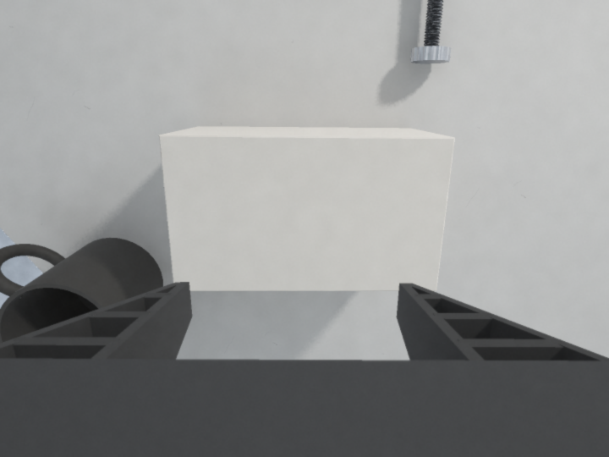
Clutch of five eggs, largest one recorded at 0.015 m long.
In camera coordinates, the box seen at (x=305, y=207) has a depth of 0.245 m.
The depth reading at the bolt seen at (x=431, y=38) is 0.292 m.
